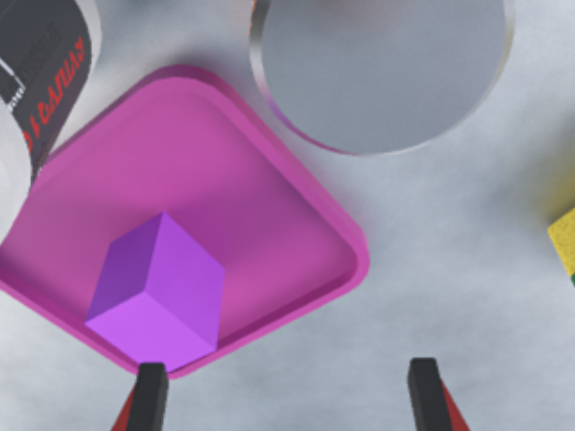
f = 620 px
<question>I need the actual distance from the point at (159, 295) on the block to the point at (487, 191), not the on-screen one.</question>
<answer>15.1 cm</answer>
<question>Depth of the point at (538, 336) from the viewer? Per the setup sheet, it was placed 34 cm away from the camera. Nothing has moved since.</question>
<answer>34 cm</answer>
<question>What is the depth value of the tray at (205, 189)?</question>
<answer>27.2 cm</answer>
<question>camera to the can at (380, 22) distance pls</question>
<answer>19.2 cm</answer>
